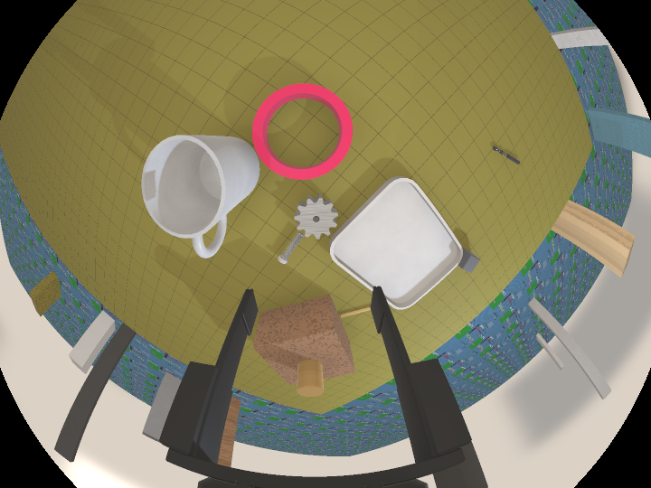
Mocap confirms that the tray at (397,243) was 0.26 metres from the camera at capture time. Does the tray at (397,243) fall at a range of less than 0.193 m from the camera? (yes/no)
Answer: no
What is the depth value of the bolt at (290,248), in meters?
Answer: 0.246 m
